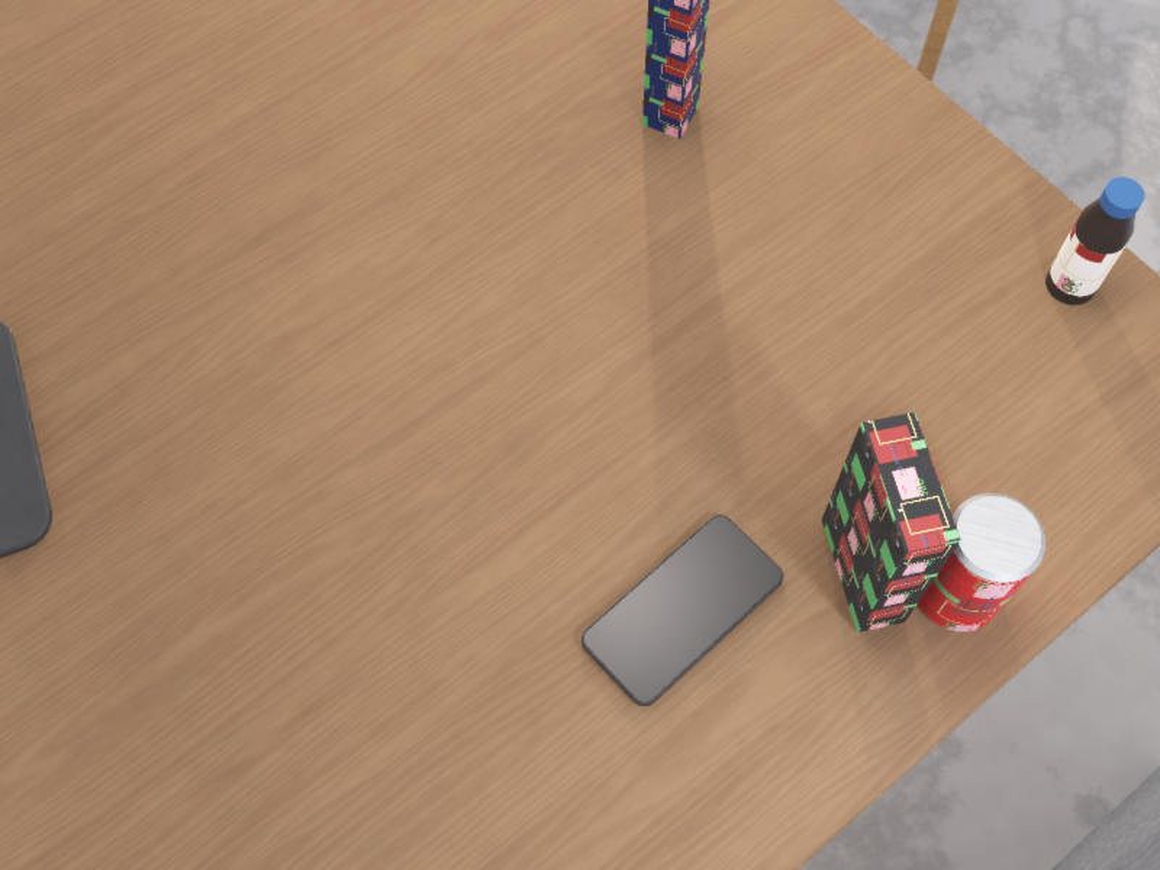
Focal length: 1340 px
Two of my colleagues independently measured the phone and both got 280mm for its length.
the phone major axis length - 280mm.
